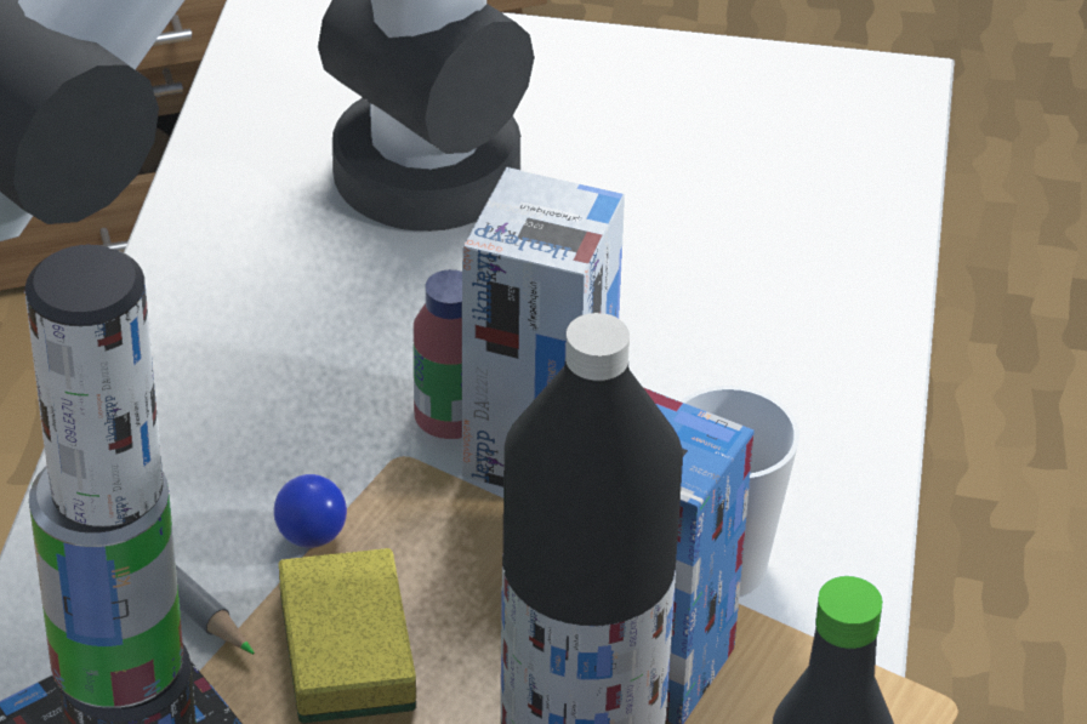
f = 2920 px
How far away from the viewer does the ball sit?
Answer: The ball has a depth from the camera of 1.68 meters.
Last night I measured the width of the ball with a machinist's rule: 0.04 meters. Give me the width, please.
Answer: Measured across, the ball comes to 0.04 meters.
